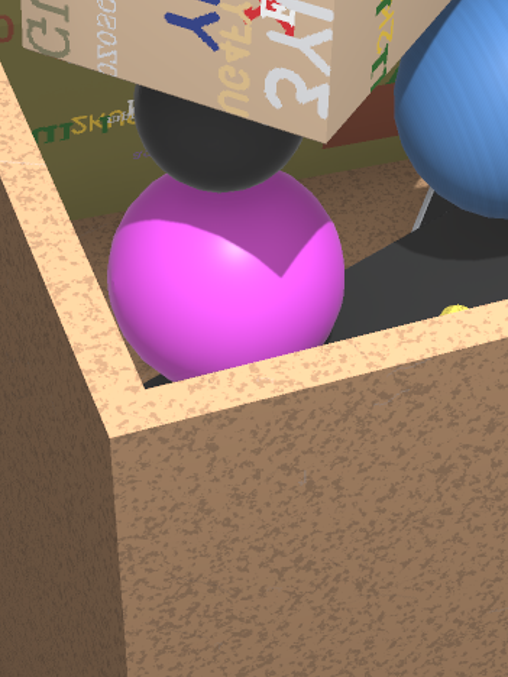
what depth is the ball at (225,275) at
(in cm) 53.6 centimeters
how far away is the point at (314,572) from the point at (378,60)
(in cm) 19.1 centimeters
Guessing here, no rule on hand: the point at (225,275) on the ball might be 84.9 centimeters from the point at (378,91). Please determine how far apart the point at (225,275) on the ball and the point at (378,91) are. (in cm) 12.6 centimeters
